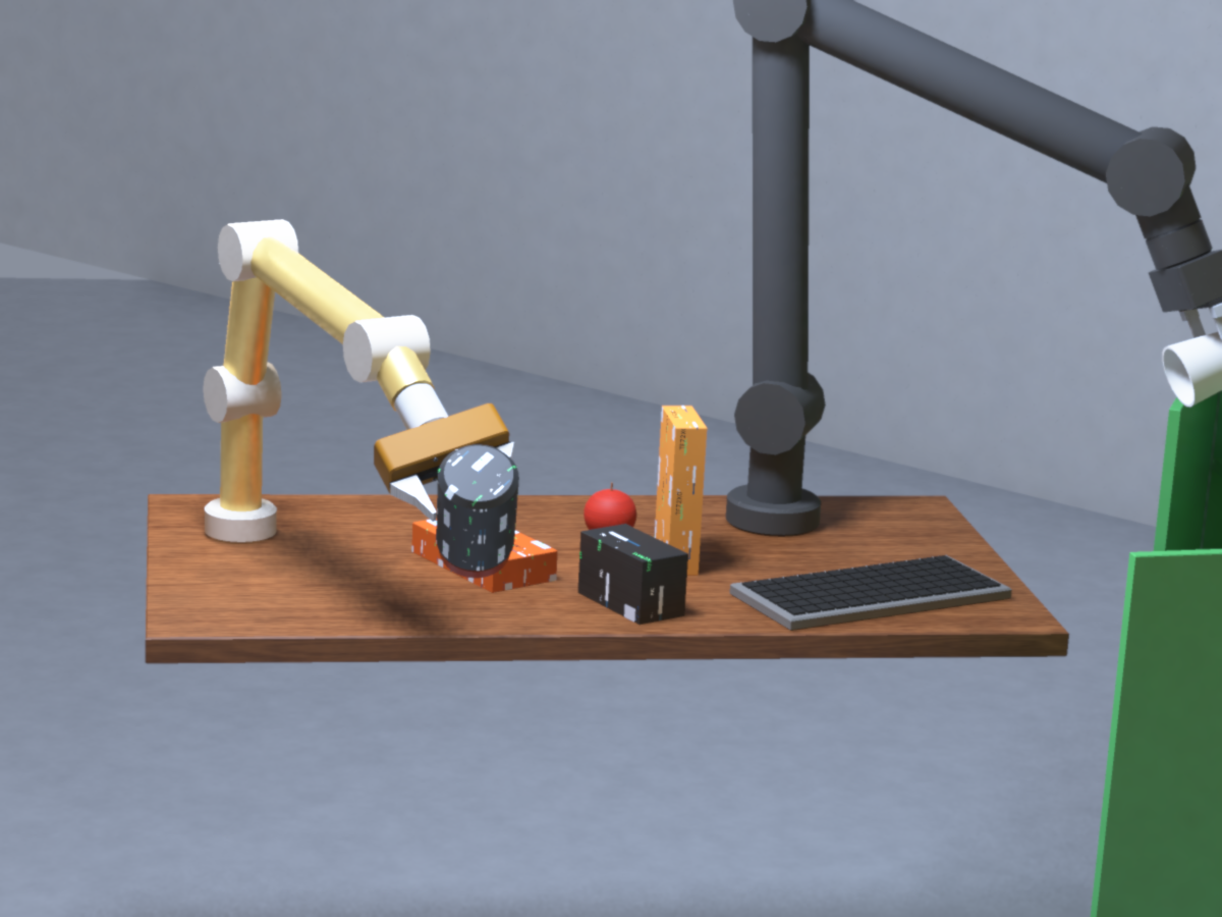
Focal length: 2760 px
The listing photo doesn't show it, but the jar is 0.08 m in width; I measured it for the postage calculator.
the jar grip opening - 0.08 m.
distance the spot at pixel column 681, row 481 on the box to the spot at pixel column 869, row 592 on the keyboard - 0.25 m.
